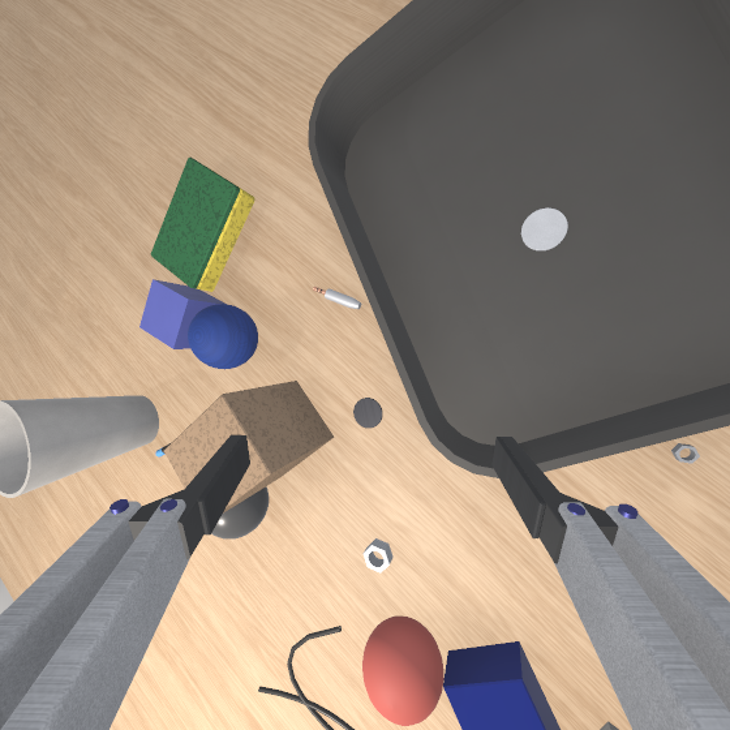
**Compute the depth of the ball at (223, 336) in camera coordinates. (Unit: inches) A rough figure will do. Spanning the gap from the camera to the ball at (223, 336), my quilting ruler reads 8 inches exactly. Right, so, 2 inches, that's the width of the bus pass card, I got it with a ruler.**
8

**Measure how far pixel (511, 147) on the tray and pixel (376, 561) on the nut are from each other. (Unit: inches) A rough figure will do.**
10

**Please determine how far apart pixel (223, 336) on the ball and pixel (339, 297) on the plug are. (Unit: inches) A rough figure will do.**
3

